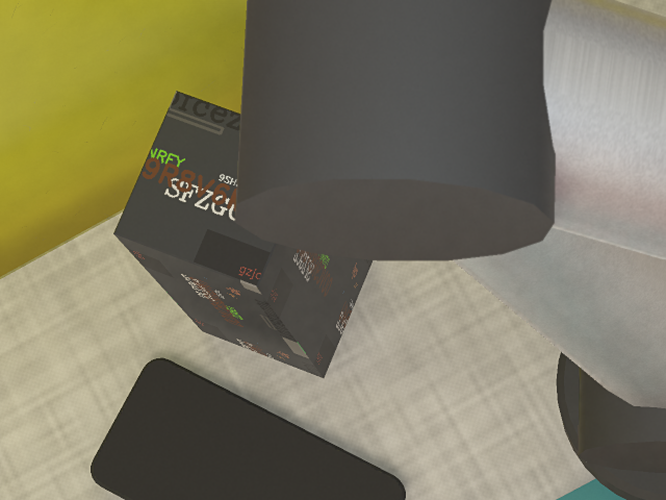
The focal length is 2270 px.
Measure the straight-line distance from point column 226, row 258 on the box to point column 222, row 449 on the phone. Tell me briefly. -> Roughly 20.8 centimeters.
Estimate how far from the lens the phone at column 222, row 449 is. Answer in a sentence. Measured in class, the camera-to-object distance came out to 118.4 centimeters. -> It's 118.4 centimeters.
